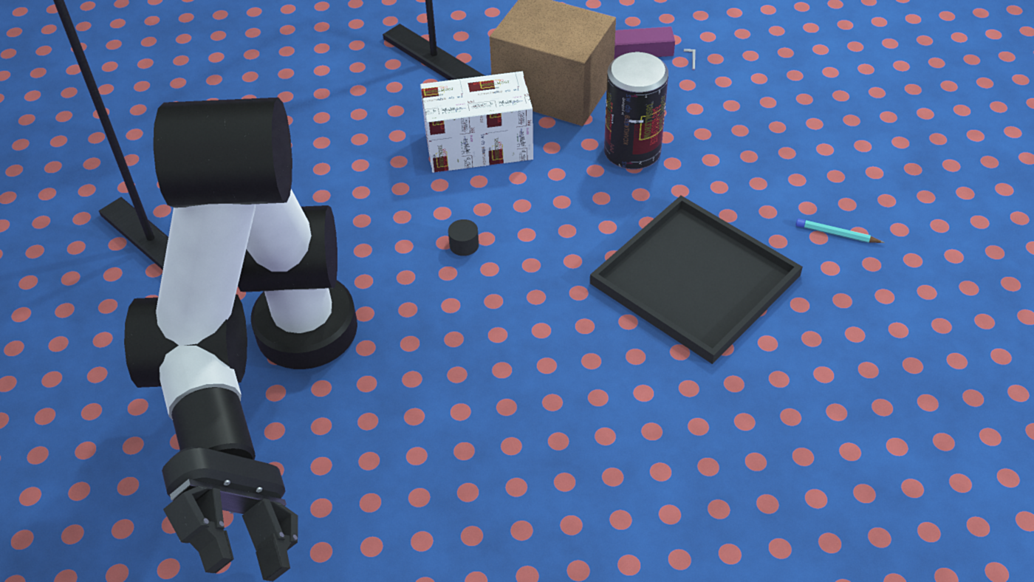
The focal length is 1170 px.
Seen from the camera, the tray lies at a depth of 4 feet.
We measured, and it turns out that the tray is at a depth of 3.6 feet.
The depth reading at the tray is 3.6 feet.
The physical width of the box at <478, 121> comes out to 0.3 feet.
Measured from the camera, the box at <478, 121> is 3.8 feet away.
